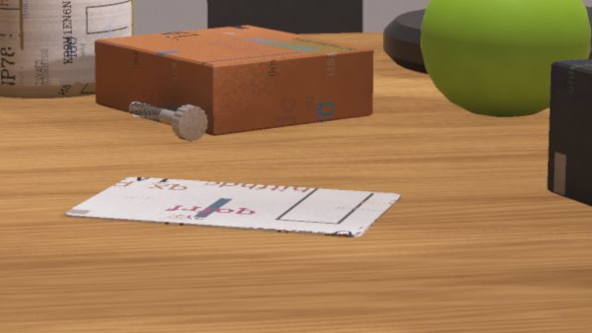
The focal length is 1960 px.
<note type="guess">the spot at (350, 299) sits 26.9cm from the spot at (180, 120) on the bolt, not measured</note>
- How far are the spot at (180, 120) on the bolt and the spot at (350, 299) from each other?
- 20.2cm
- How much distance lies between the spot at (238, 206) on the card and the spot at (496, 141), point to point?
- Roughly 13.5cm in a straight line.
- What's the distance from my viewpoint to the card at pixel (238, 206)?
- Looks like 56cm.
